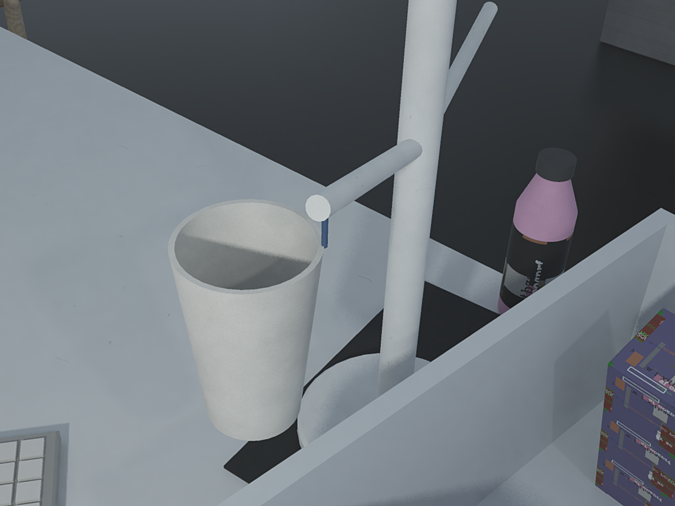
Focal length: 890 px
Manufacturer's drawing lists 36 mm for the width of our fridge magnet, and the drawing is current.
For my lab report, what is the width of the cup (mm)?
Something like 64 mm.
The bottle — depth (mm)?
About 715 mm.
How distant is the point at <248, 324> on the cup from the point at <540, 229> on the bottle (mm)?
Close to 371 mm.
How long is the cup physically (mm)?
Maybe 125 mm.
